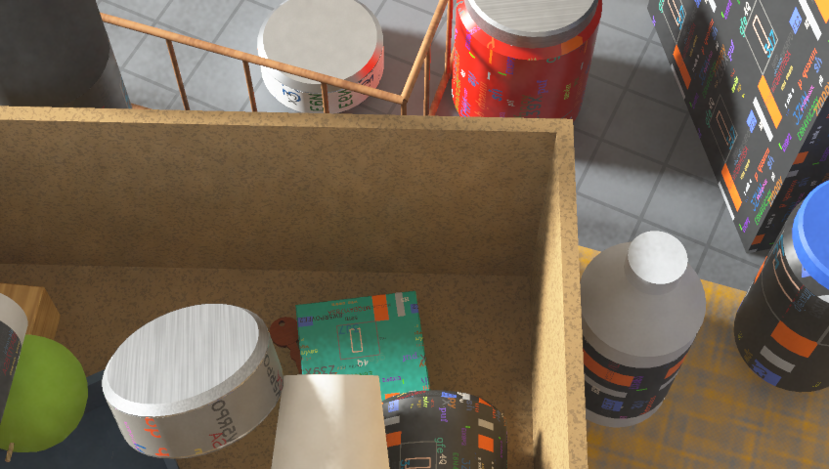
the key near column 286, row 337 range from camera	77.5 cm
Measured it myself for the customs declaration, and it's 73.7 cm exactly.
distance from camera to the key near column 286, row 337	73.7 cm
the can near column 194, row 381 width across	7.8 cm
